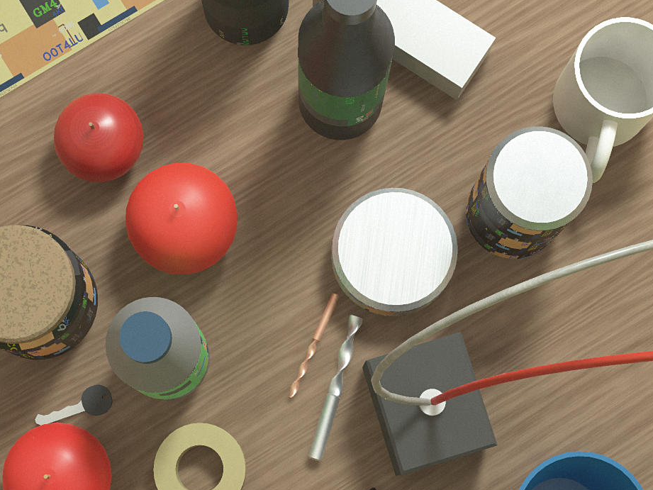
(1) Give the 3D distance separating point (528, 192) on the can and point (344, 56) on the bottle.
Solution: ~14.3 centimeters
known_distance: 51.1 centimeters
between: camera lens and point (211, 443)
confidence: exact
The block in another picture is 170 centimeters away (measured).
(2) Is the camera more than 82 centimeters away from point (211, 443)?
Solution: no
